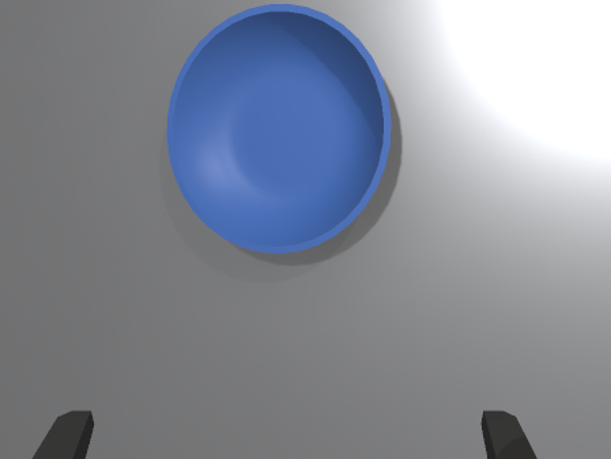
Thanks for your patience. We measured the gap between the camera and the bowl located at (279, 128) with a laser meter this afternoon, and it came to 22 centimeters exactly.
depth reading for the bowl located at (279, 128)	22 centimeters
